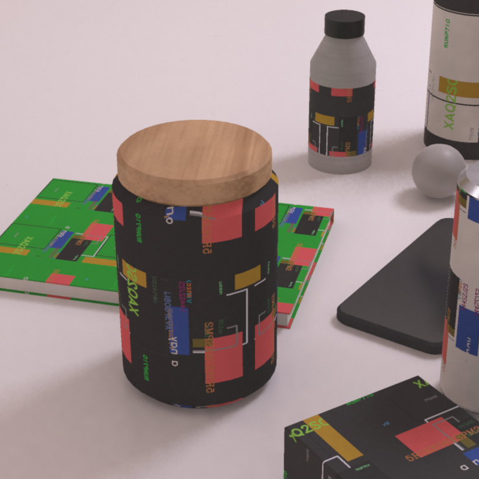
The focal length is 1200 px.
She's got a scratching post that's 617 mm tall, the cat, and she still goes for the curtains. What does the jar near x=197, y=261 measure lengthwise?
~157 mm

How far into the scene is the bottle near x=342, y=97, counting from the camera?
~899 mm

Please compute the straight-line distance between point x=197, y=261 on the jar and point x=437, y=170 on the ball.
~309 mm

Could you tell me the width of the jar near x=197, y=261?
~86 mm

